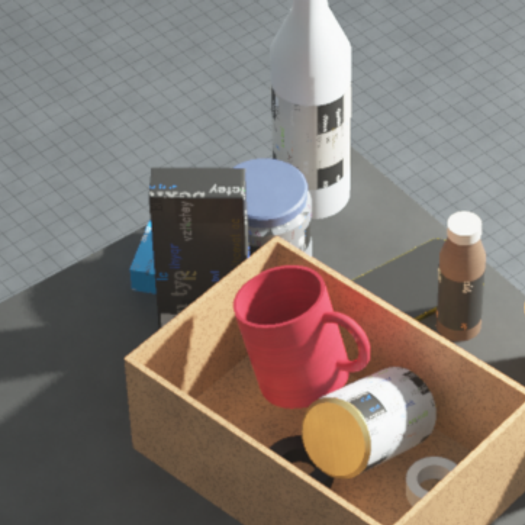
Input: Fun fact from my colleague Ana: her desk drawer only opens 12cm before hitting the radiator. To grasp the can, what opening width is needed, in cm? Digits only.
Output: 7
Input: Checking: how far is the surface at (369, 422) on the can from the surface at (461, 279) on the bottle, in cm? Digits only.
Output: 21
